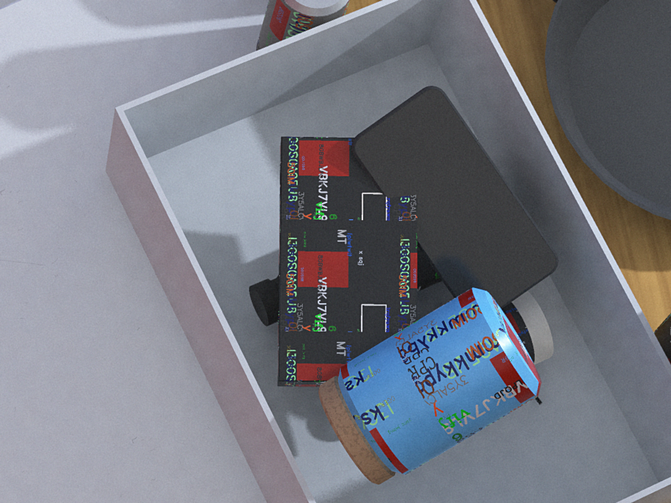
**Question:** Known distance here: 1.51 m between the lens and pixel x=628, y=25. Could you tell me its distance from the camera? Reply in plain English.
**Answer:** The camera sees pixel x=628, y=25 at a depth of 1.51 m.

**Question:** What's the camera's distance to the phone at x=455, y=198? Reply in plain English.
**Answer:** Relative to the camera, the phone at x=455, y=198 sits at a depth of 1.35 m.

